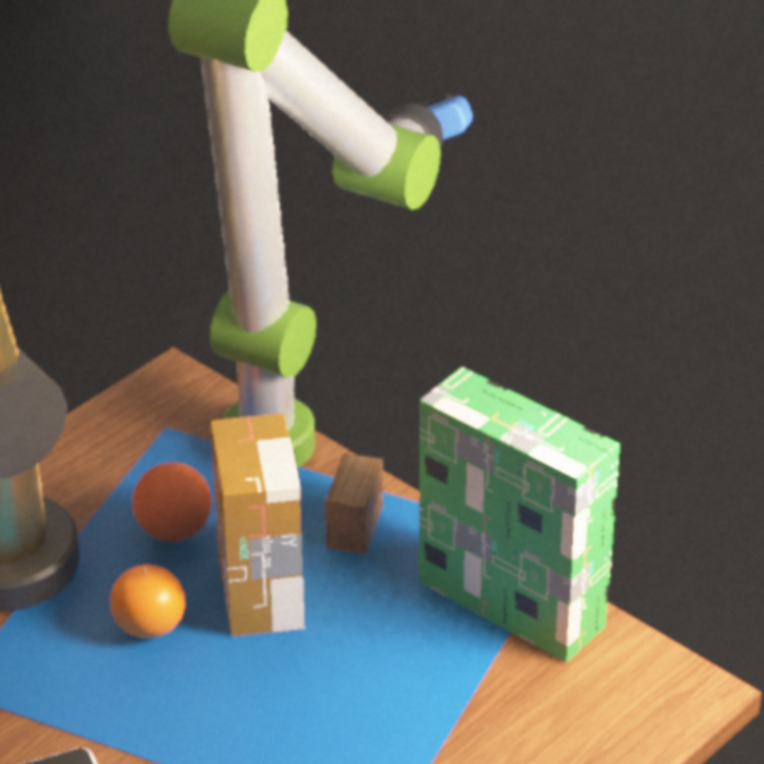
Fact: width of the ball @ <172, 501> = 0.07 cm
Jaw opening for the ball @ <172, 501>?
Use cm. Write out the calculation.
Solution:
0.07 cm can't be right, so I'll go by the picture.
Depth ≈ 225.6 cm
Endpoints: (143, 473), (199, 529)
Apparent span = sqrt((199 - 143)^2 + (529 - 473)^2) = 79 px
Focal length ≈ 2510 px
Physical span = depth * apparent span / focal length = 225.6 * 79 / 2510 = 7.1 cm
